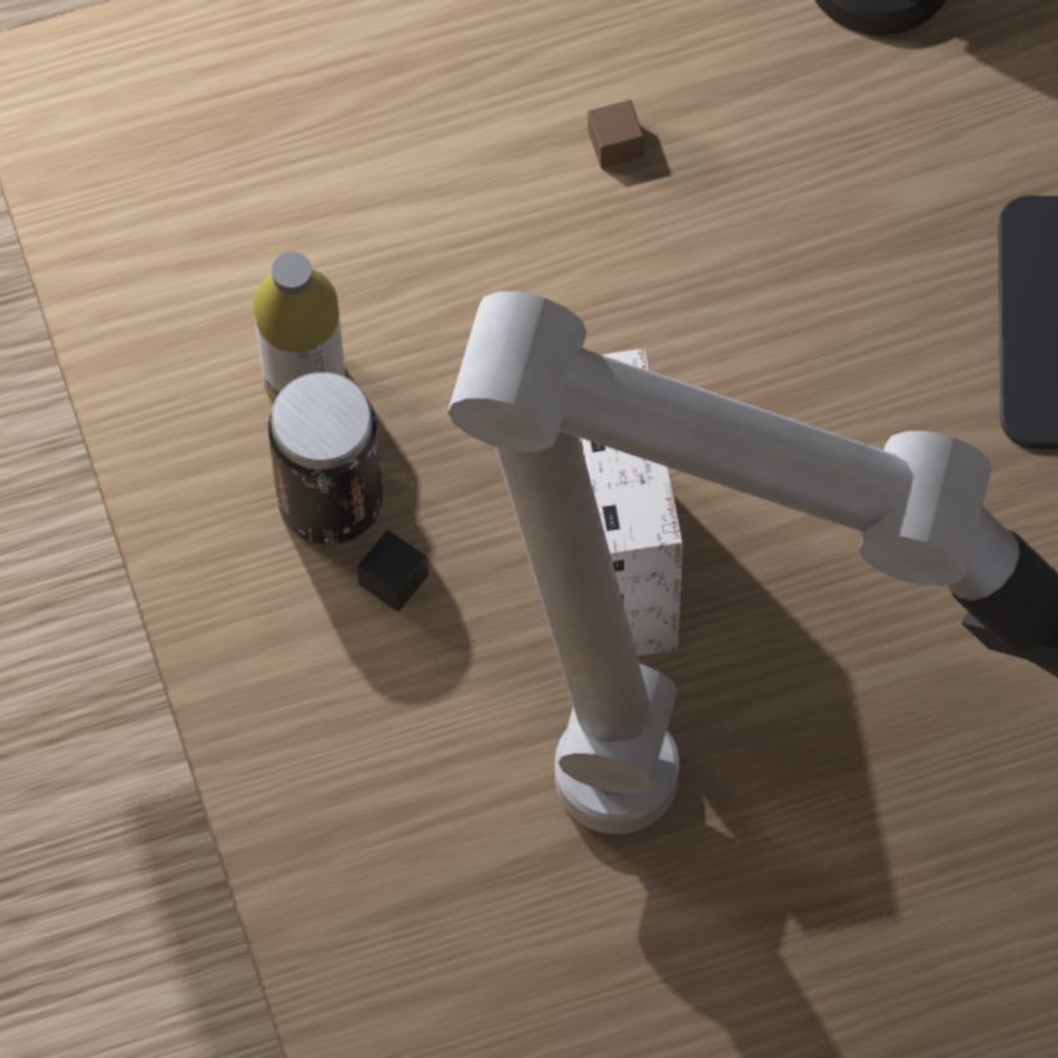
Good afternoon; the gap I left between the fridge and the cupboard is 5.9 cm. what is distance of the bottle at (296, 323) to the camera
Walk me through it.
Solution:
Actual size ≈ 6.3 cm
Opposite edges: (256, 330), (338, 319)
Size in the image = sqrt((338 - 256)^2 + (330 - 319)^2) = 83 px
Focal length ≈ 5000 px
Depth = focal length * actual size / size in the image = 5000 * 6.3 / 83 = 379.5 cm
